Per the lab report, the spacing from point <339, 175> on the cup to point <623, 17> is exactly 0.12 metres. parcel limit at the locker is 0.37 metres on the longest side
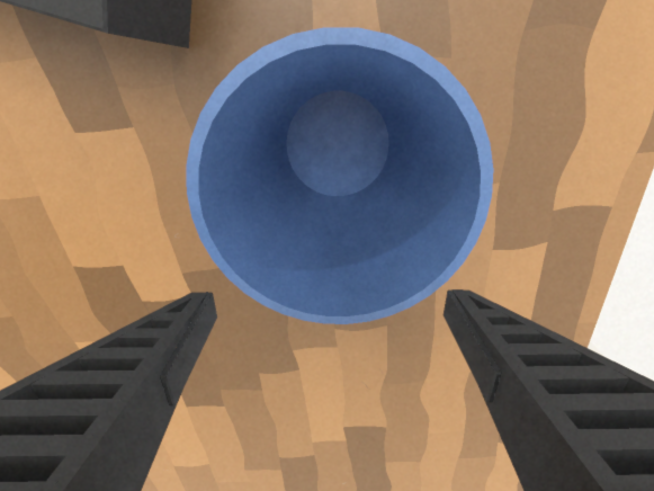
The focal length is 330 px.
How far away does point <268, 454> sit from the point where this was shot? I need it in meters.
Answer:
0.25 metres.
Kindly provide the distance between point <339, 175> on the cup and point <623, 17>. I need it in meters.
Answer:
0.12 metres.
